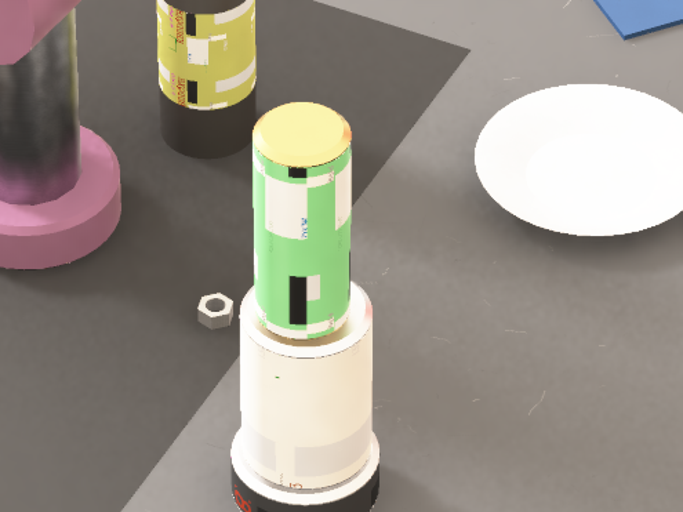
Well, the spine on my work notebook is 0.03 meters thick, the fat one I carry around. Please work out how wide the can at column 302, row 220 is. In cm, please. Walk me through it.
Depth: about 269.8 cm
Opposite edges: (254, 221), (349, 221)
Apparent size = 349 - 254 = 95 px
Focal length: about 4970 px
Real size = depth * apparent size / focal length = 269.8 * 95 / 4970 = 5.2 cm
